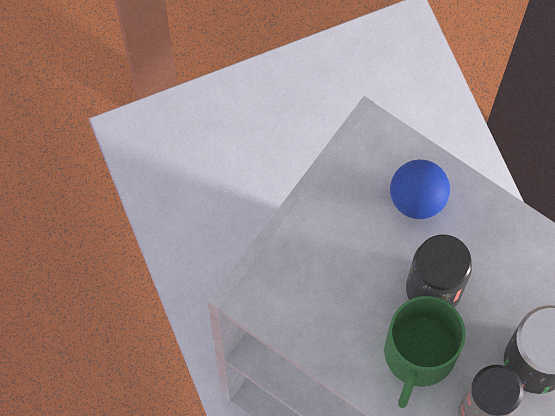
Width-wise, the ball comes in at 0.06 m.
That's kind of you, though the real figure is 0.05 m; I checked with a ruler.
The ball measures 0.05 m across.
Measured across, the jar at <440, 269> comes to 0.05 m.
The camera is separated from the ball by 1.39 m.
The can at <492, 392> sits 1.28 m from the camera.
